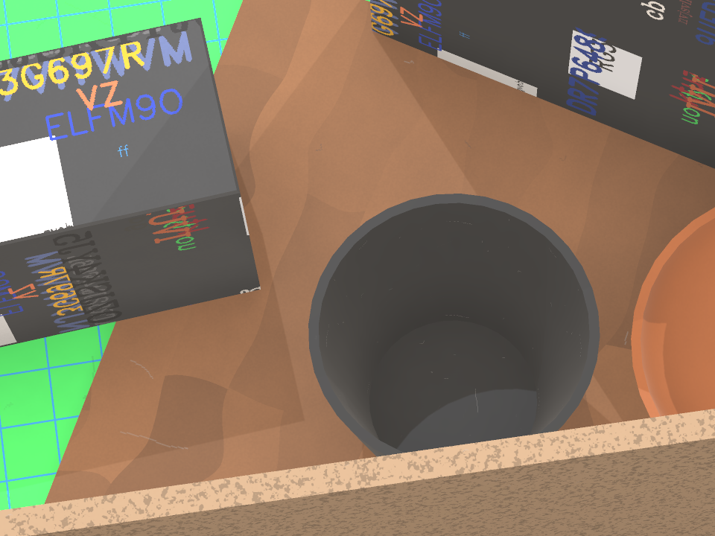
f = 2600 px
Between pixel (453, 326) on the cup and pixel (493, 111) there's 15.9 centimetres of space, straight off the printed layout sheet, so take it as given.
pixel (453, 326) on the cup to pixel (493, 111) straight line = 15.9 centimetres
